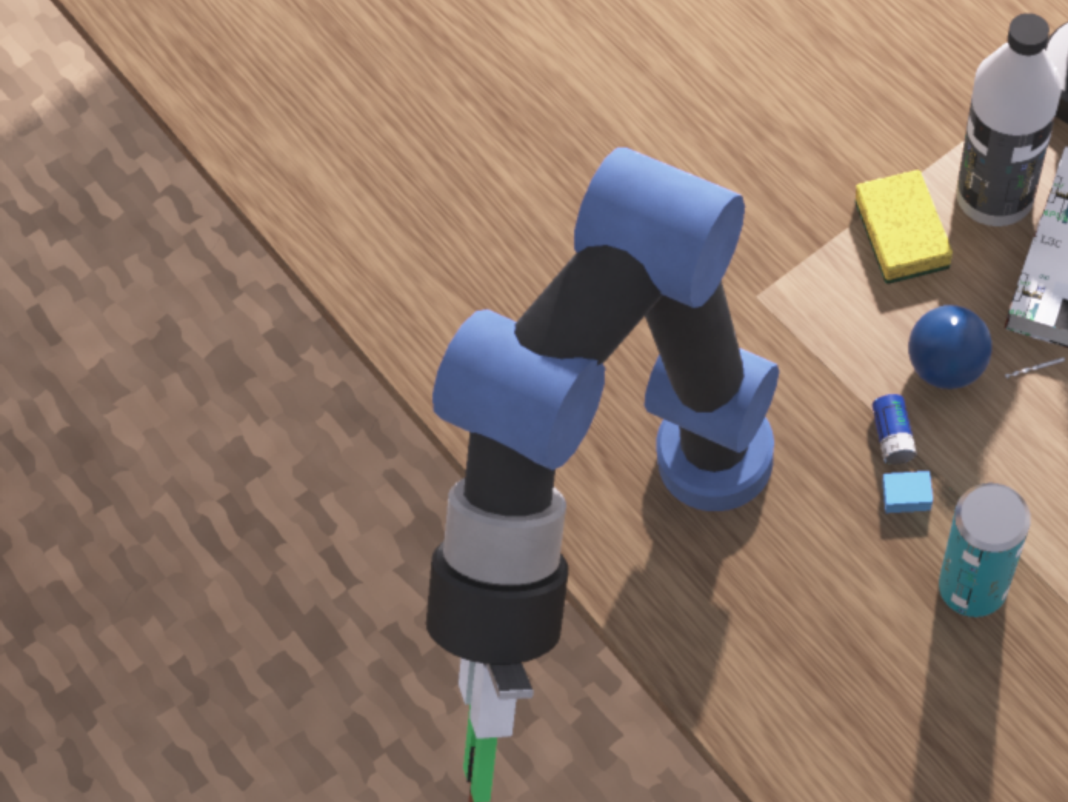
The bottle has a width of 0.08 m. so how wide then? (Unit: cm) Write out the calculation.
True span = 8.0 cm (your figure)
There's nothing to calculate: the width is 8.0 cm.
